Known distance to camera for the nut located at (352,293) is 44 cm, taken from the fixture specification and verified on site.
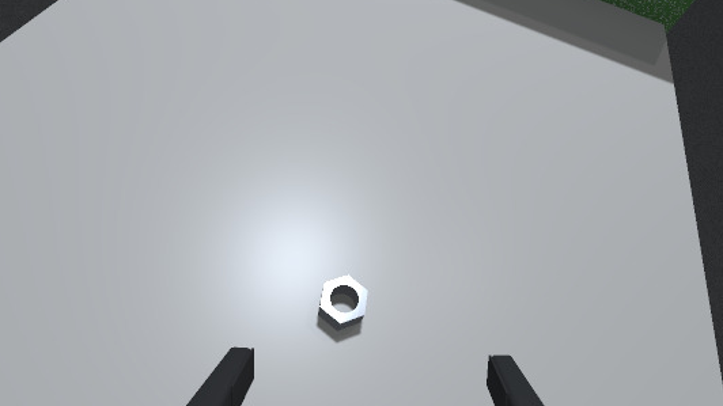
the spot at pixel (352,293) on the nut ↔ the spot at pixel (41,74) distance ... 42 cm.
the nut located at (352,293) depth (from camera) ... 44 cm.
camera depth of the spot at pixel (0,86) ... 51 cm.
